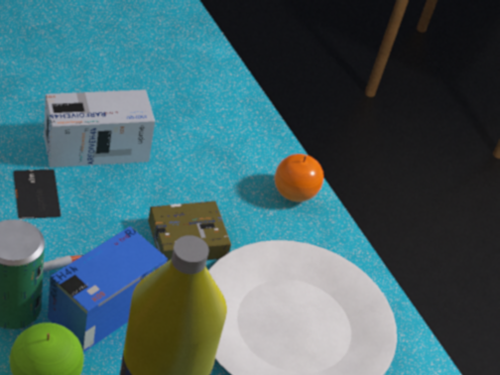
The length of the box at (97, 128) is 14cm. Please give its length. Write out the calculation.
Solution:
Actual span: about 14.0 cm, as given
No estimate is needed, so the answer is 14.0 cm.
